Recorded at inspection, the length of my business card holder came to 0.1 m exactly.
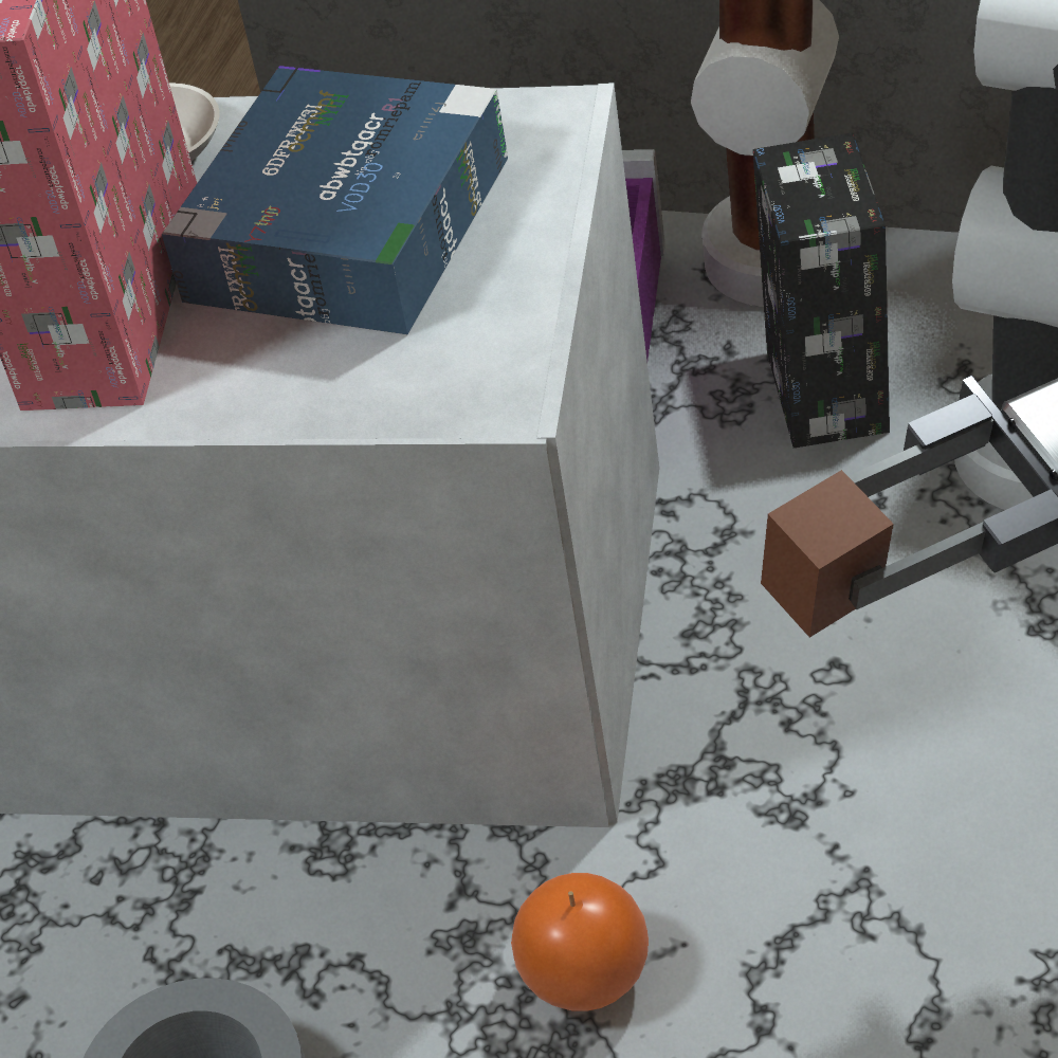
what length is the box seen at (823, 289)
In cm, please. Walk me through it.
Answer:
Distance from the camera ≈ 146.4 cm
Edges: (815, 139), (836, 440)
Apparent span = √((836 − 815)² + (440 − 139)²) = 302 px
Focal length ≈ 2330 px
Actual span = distance from the camera × apparent span / focal length = 146.4 × 302 / 2330 = 19.0 cm
